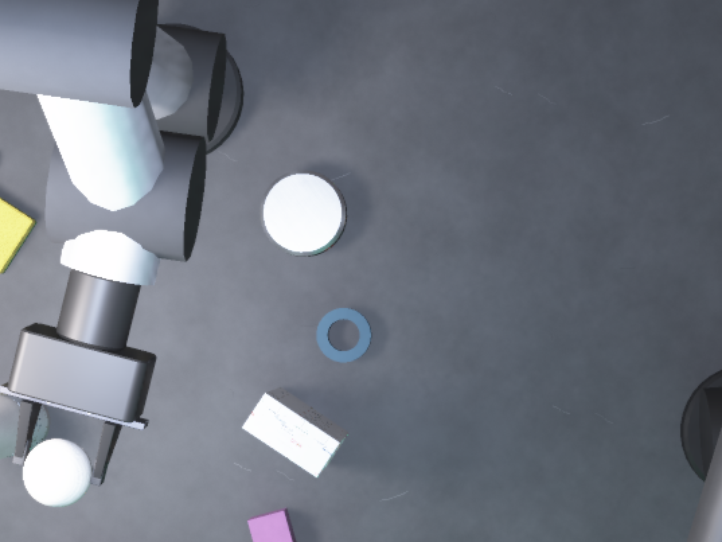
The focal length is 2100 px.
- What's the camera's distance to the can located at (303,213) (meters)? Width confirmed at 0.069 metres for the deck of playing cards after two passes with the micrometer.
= 2.08
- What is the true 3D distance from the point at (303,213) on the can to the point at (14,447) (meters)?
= 0.36
